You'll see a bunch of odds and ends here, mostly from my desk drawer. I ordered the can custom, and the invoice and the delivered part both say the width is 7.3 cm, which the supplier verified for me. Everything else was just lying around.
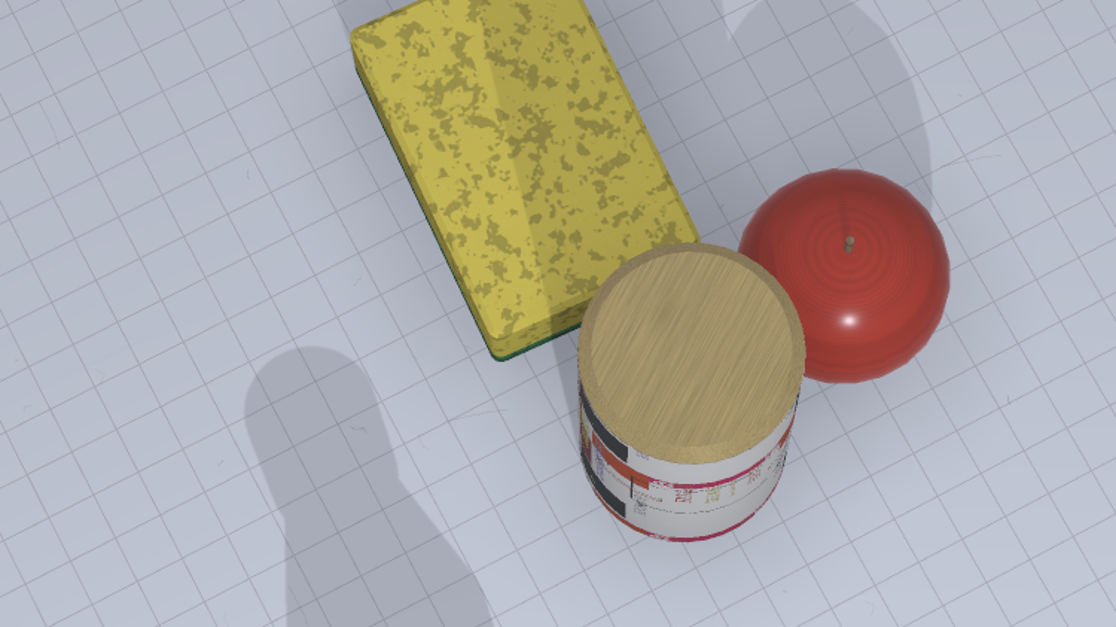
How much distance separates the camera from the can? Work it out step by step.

True size ≈ 7.3 cm (as stated)
Endpoints: (578, 392), (799, 392)
Size in the image = 799 - 578 = 221 px
Focal length ≈ 3840 px
Distance = focal length * true size / size in the image = 3840 * 7.3 / 221 = 126.8 cm
